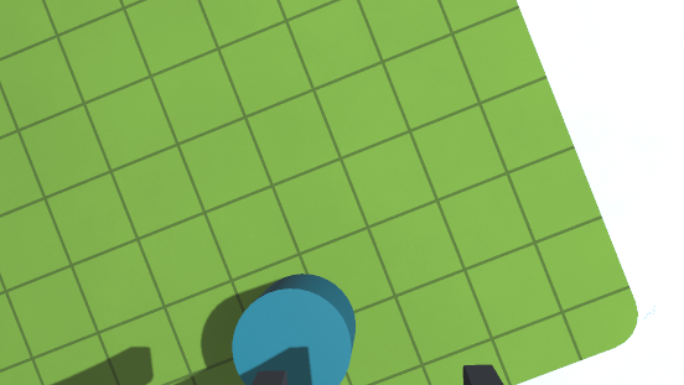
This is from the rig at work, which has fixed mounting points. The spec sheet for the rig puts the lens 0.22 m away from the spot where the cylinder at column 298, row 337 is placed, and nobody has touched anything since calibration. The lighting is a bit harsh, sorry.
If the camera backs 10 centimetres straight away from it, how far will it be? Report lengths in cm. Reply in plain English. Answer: It works out to 32 centimetres.
